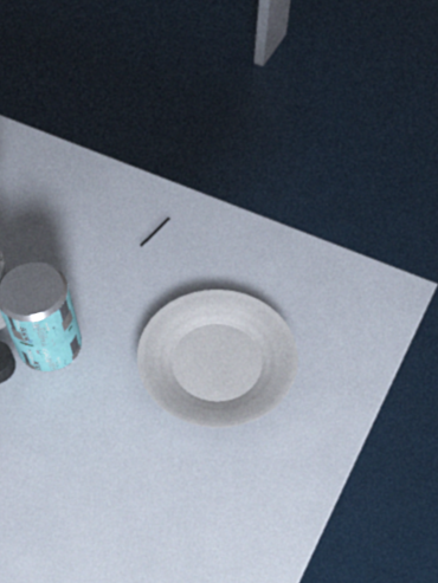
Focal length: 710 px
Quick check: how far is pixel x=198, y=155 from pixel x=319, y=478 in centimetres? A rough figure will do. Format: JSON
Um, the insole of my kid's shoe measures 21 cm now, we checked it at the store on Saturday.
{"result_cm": 172}
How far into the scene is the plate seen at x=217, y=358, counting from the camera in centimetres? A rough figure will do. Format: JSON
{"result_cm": 79}
